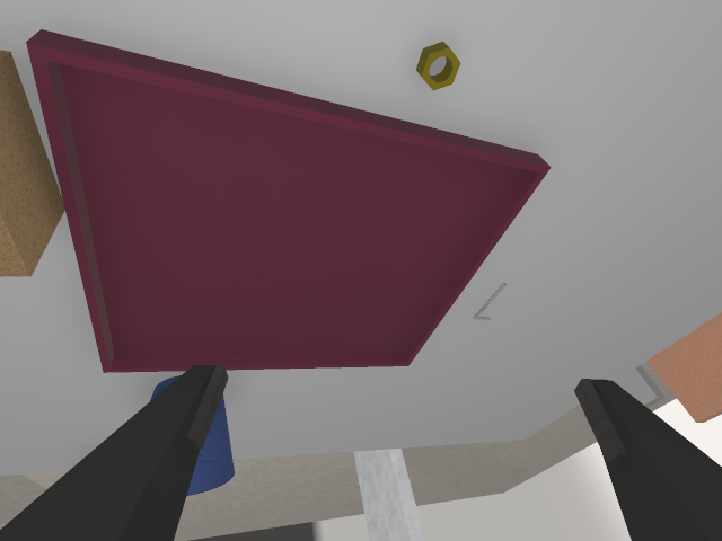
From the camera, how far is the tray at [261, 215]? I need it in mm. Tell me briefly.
258 millimeters from the camera.
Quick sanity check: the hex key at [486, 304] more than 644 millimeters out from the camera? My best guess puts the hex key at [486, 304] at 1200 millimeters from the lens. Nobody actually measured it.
No
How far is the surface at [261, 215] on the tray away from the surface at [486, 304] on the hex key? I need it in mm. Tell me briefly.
Around 248 millimeters, point to point.
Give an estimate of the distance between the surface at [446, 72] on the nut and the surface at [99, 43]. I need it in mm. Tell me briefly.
168 millimeters
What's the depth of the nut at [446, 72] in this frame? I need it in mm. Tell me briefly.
It's about 212 millimeters away.
